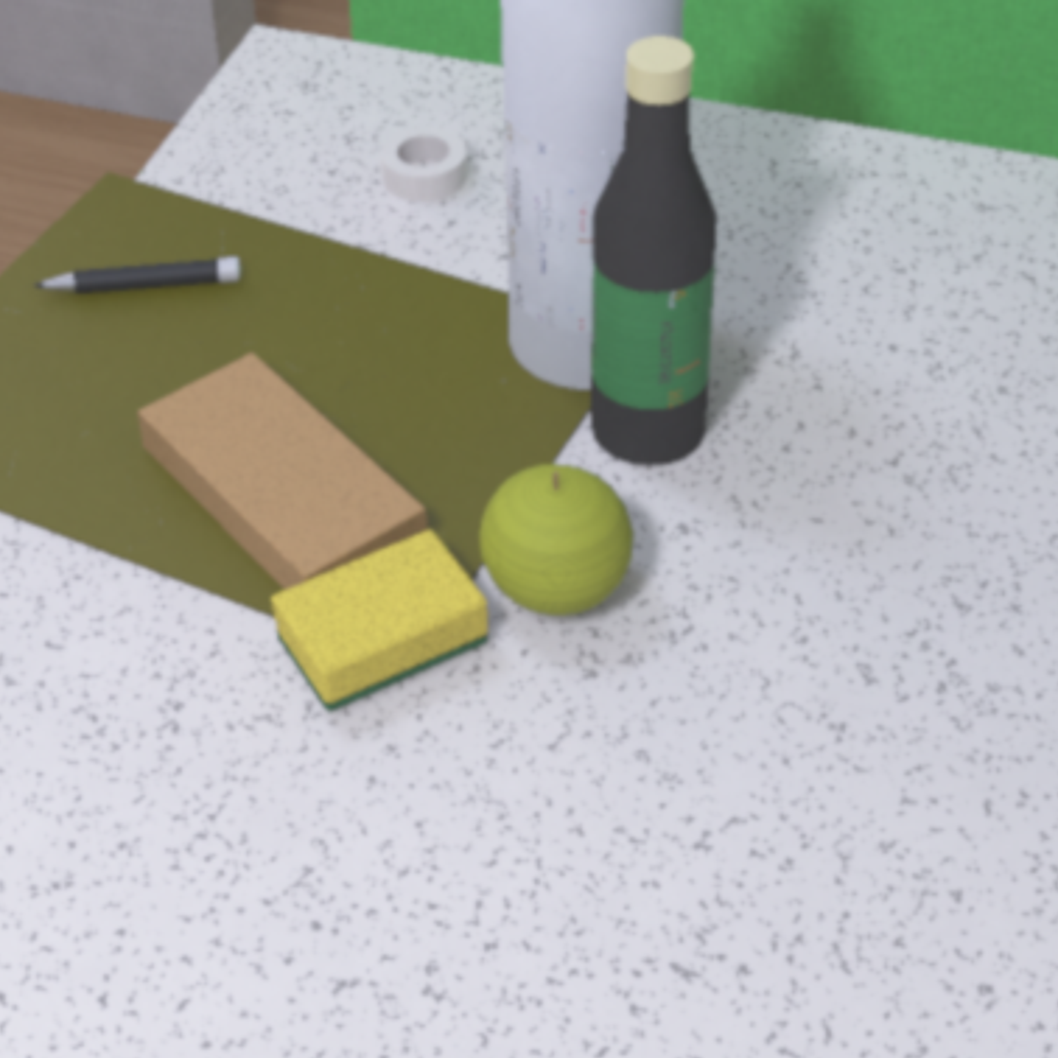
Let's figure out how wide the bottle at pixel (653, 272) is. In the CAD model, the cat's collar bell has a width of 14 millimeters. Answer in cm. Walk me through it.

Depth ≈ 105.7 cm
Opposite edges: (594, 251), (715, 251)
Size in the image = 715 − 594 = 121 px
Focal length ≈ 2210 px
True size = depth × size in the image / focal length = 105.7 × 121 / 2210 = 5.8 cm
